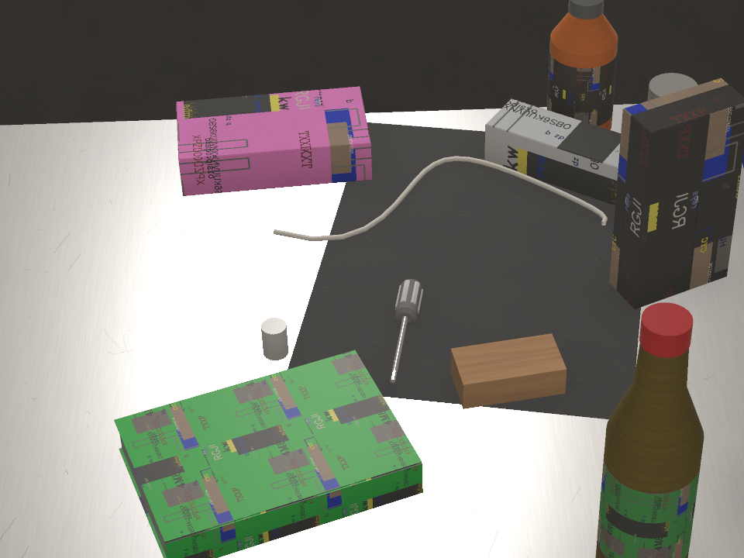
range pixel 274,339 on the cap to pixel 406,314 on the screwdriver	4.2 inches
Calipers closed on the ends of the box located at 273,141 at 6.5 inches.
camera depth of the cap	52 inches
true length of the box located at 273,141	6.5 inches
